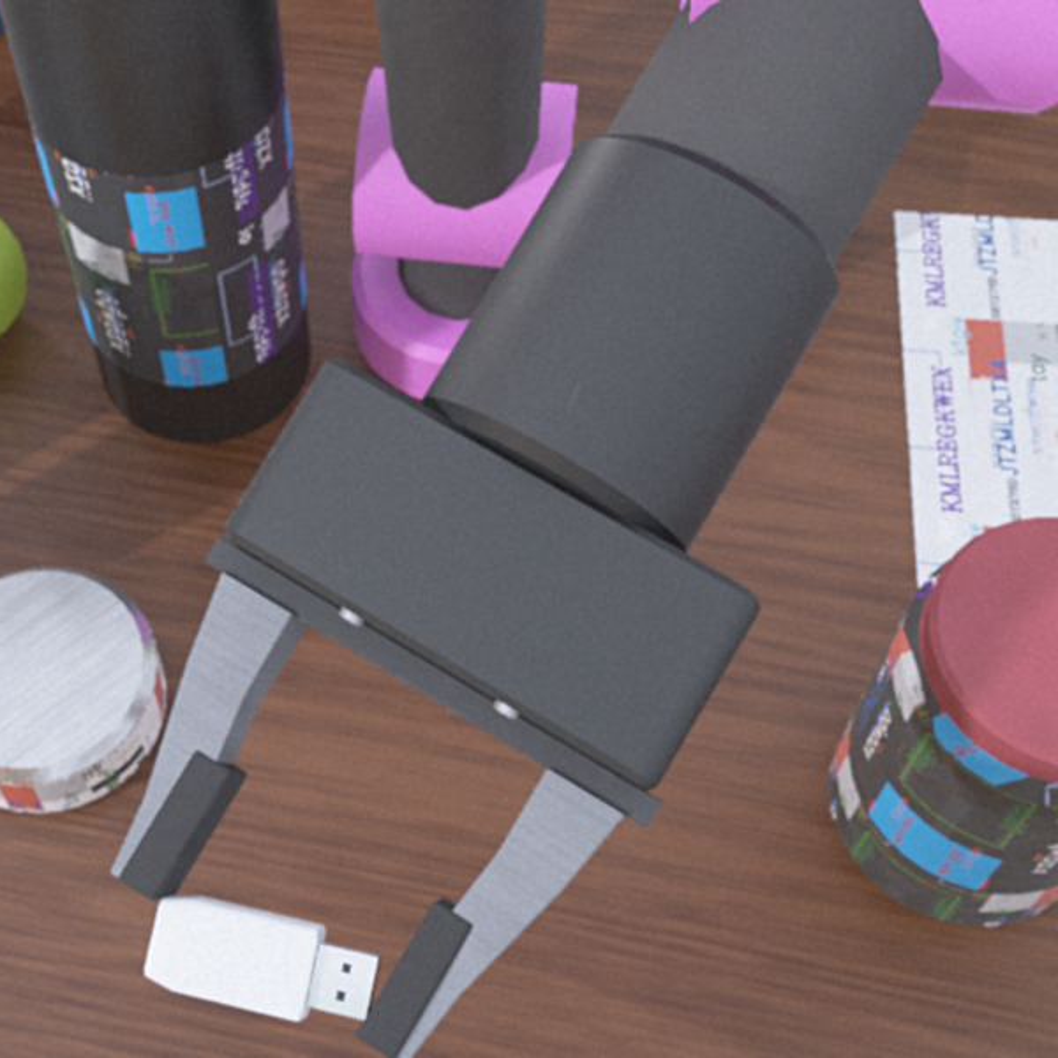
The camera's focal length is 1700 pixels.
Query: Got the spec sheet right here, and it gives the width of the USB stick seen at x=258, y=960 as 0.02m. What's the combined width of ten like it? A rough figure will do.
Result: 0.2m.
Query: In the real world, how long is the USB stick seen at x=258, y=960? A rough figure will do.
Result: Roughly 0.05m.
